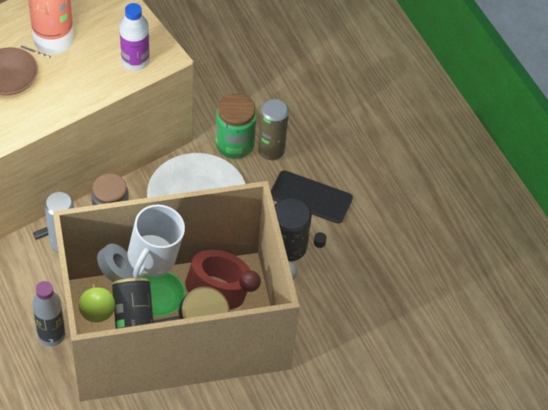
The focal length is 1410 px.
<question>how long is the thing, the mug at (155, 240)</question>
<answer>0.12 m</answer>
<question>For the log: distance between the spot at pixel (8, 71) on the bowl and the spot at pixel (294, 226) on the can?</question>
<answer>0.6 m</answer>
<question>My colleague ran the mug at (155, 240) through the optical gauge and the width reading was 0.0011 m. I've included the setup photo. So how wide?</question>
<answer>About 0.08 m, going by the photo. Is 0.0011 m a typo?</answer>
